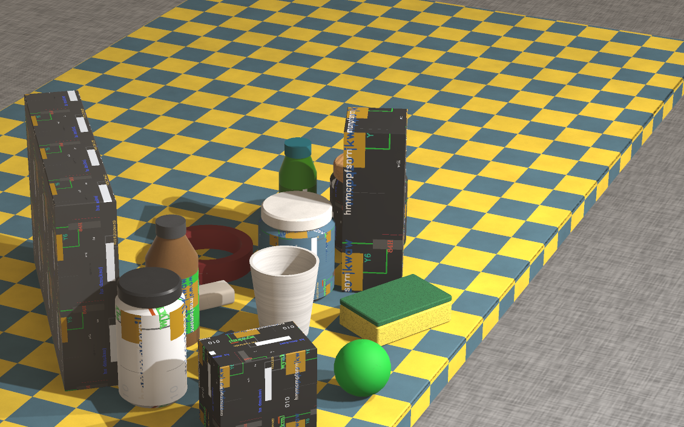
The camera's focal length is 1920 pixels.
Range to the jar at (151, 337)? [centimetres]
178
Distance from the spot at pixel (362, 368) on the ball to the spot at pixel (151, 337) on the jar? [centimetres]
20
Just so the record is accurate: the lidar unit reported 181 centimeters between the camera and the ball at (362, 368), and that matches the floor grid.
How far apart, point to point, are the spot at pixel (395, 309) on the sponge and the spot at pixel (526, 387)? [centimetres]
132
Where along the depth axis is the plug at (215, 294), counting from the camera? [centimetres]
200
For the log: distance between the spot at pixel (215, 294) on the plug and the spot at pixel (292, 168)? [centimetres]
19
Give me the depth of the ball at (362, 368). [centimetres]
181
